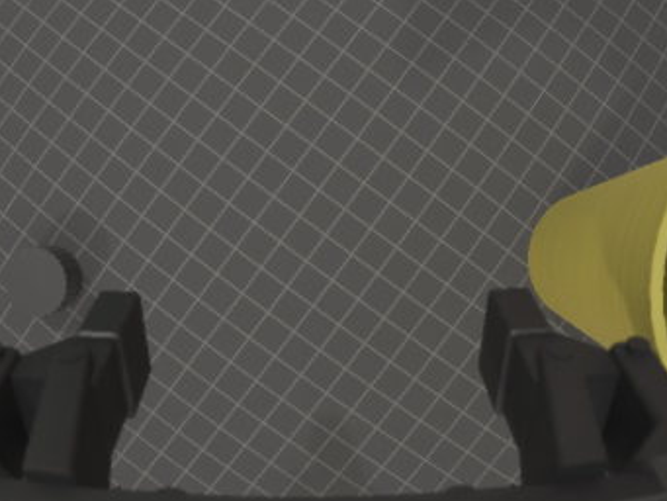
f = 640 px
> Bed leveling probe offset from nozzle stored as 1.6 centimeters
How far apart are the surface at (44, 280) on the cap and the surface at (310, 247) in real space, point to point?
About 9.7 centimeters, straight-line.
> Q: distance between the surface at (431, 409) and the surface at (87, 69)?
Around 18.4 centimeters.
